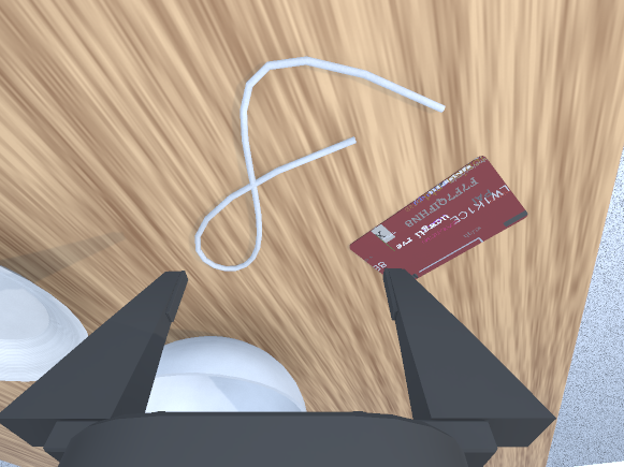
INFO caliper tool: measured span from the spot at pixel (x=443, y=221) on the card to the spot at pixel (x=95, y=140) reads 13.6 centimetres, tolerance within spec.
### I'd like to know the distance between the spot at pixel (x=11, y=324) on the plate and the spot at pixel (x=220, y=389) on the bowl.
12.5 centimetres

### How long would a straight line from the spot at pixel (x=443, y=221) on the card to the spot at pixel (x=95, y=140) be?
13.6 centimetres

